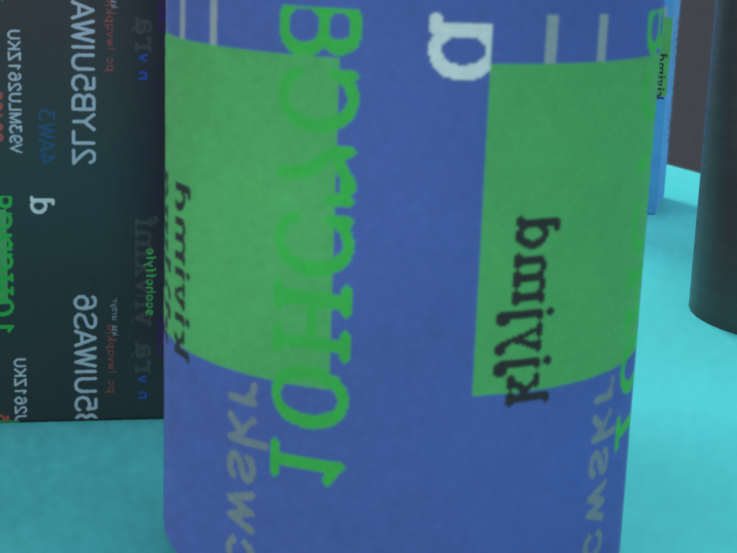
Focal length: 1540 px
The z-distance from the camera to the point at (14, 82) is 0.288 metres.
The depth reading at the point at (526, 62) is 0.198 metres.
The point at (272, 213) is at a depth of 0.206 metres.
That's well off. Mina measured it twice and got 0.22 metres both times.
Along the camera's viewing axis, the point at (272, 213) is 0.22 metres out.
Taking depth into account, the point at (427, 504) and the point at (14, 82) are 0.136 metres apart.
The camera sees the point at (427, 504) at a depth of 0.225 metres.
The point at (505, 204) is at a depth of 0.216 metres.
